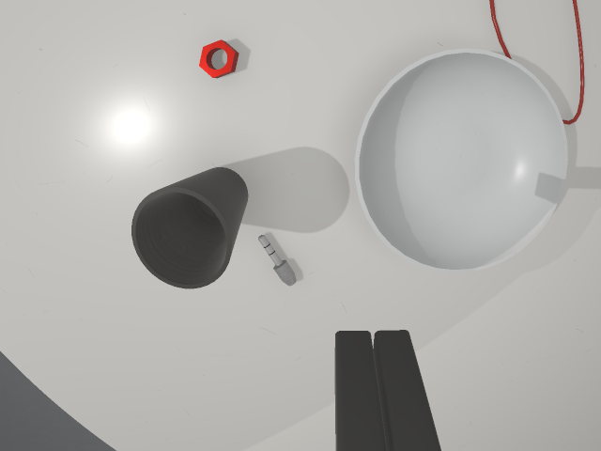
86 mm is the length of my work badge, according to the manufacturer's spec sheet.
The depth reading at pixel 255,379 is 380 mm.
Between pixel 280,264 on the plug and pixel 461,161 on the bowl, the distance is 173 mm.
